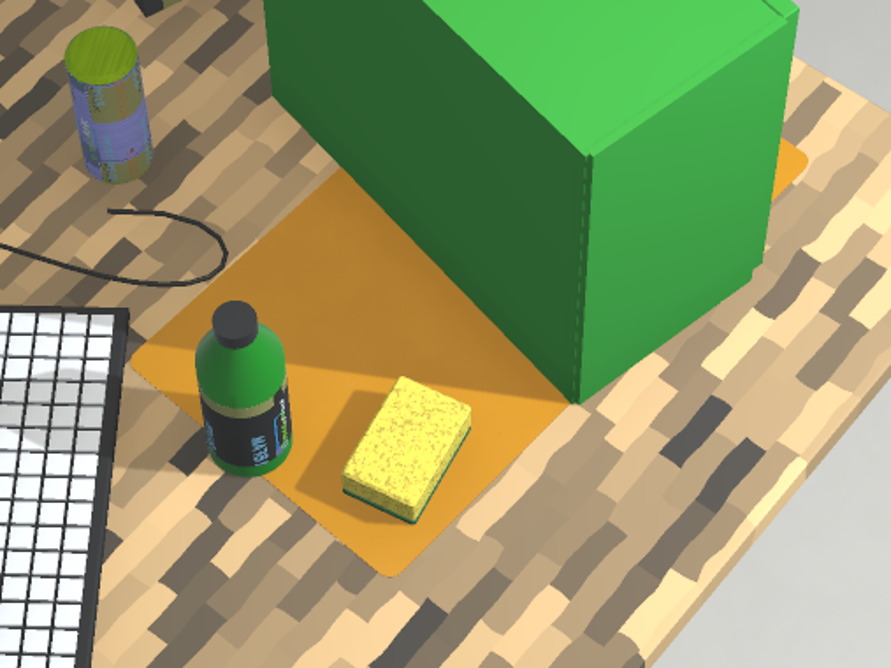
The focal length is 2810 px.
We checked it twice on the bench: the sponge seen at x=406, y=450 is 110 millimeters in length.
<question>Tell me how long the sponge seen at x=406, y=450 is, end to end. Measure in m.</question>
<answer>The stated value is 0.11 m.</answer>
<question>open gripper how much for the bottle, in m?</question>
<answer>0.07 m wide.</answer>
